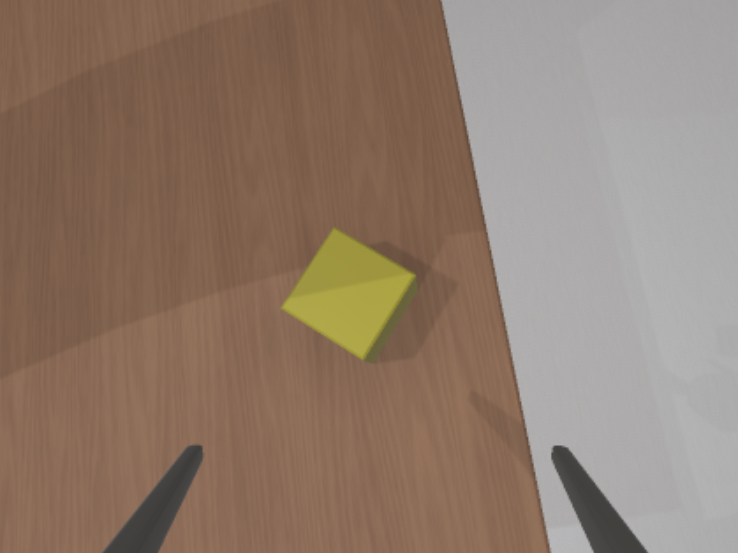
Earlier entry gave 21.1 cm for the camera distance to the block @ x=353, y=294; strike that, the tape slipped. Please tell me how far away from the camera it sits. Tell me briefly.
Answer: The depth is 23.3 cm.
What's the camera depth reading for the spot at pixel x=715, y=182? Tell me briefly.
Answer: Roughly 117.6 cm.
